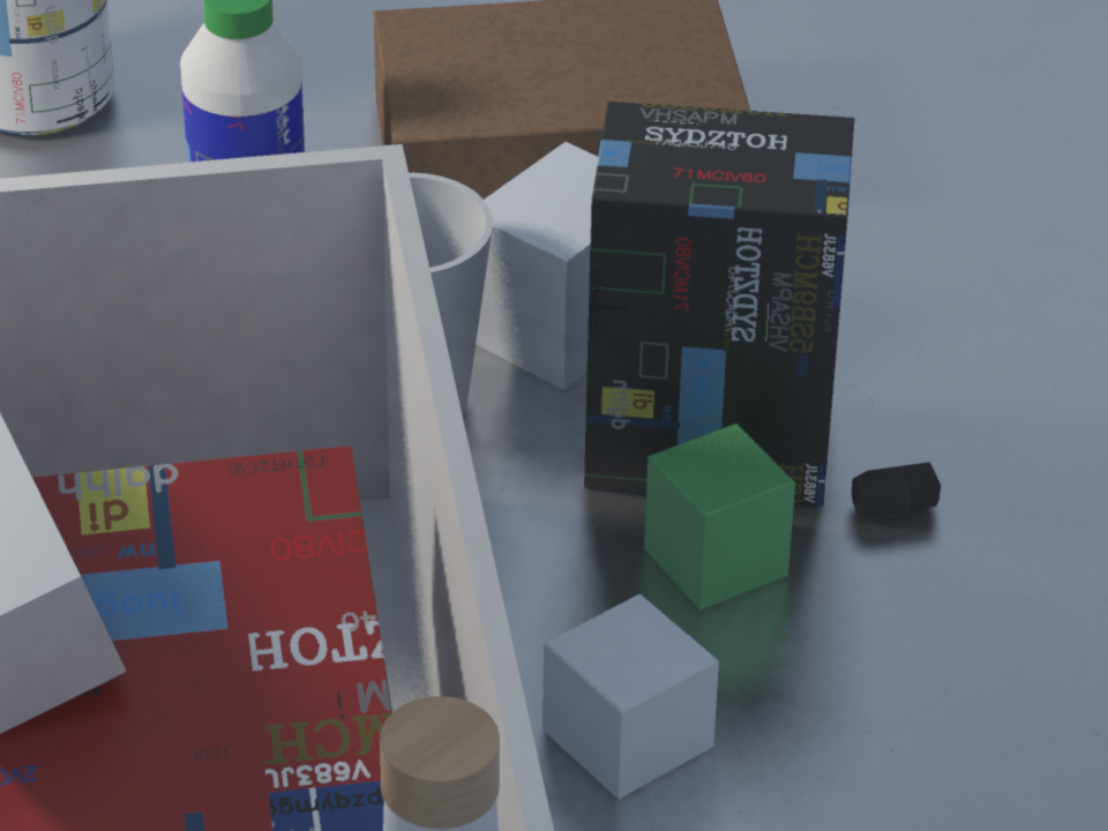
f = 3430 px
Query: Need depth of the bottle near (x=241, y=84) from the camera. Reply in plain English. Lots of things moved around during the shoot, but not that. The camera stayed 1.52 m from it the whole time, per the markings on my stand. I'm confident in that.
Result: No need to estimate: it's 1.52 m.
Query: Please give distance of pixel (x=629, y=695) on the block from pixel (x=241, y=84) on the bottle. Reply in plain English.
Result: It comes to 0.39 m.
